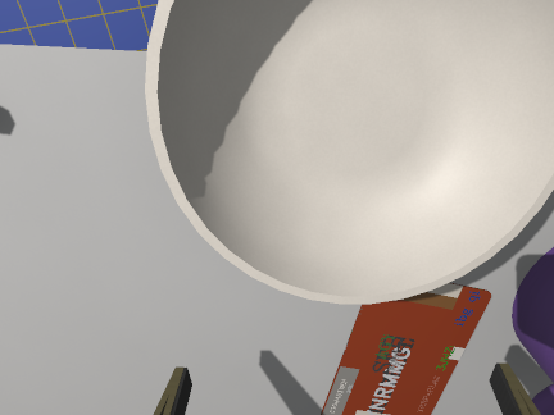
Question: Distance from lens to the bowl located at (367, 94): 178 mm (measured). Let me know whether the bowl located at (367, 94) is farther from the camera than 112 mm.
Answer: Yes.

